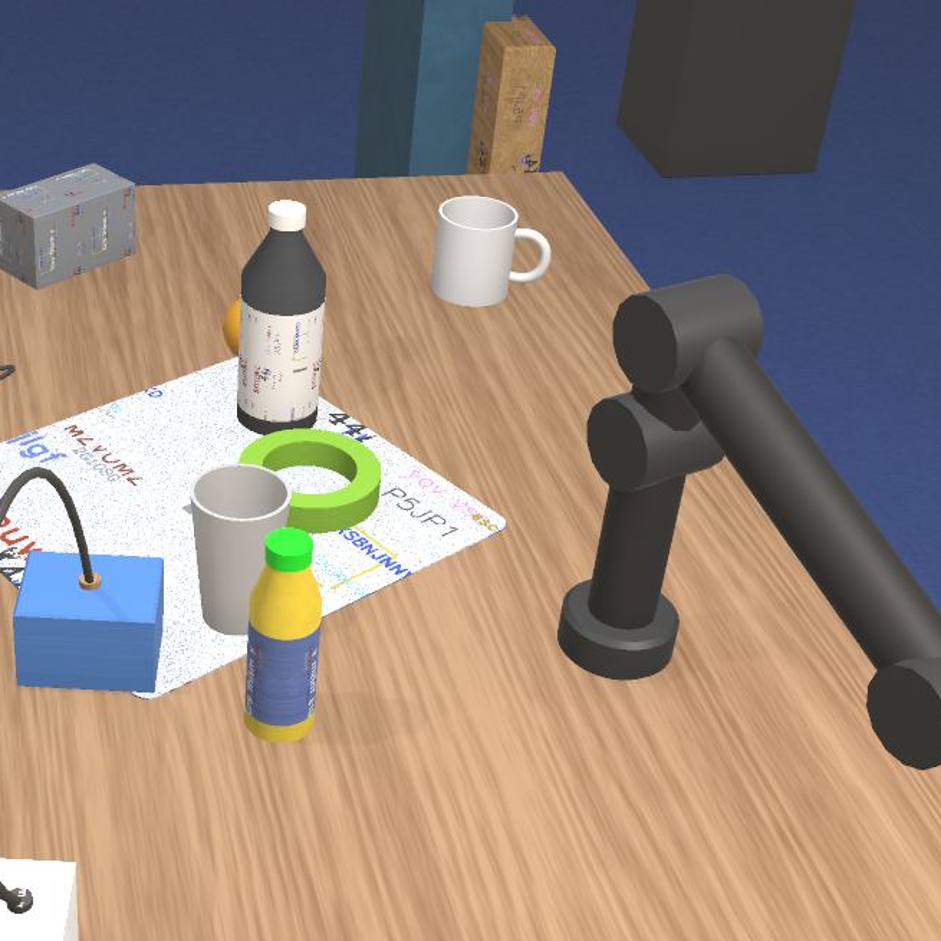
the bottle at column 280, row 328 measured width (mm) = 67
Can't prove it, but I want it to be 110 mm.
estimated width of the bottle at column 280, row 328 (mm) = 67
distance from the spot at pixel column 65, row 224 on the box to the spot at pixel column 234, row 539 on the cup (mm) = 575
